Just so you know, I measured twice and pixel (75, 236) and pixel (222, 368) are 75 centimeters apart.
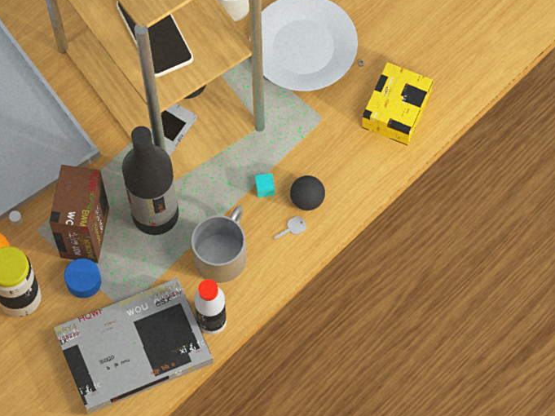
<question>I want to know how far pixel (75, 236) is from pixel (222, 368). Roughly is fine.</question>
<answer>75 centimeters</answer>
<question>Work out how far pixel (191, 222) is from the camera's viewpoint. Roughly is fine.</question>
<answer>216 centimeters</answer>
